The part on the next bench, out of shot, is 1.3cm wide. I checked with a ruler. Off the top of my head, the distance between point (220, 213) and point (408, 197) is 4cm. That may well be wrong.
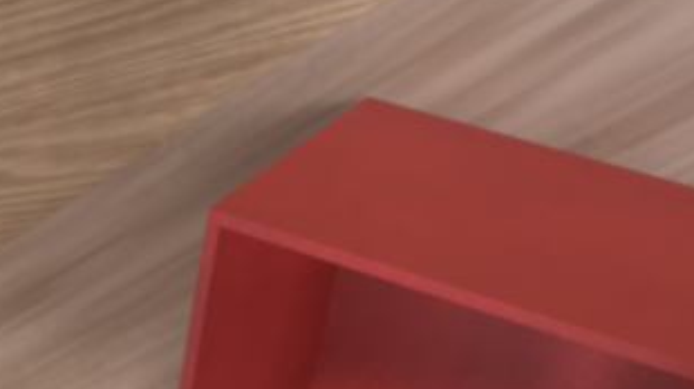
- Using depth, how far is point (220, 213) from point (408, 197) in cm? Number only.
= 3.6
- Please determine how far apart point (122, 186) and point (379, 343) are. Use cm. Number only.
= 7.7
